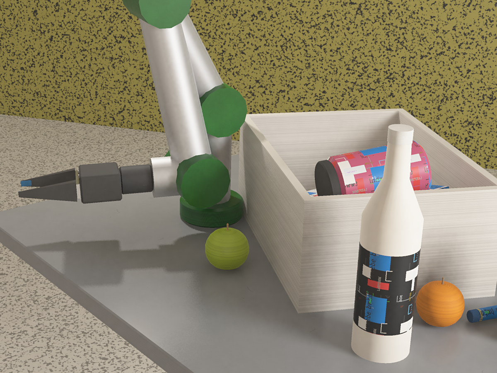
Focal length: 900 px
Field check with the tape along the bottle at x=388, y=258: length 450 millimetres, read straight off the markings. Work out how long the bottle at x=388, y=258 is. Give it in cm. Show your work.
Real span = 45.0 cm, as given
There's nothing to calculate: the length is 45.0 cm.
